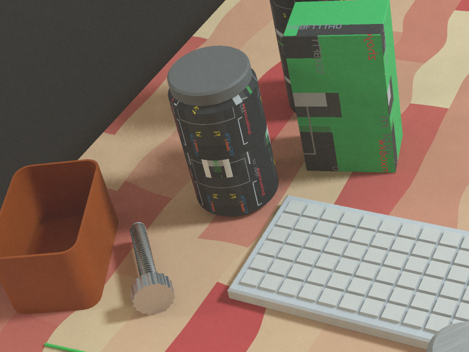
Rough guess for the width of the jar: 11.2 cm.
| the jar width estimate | 8.2 cm |
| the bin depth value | 99.5 cm |
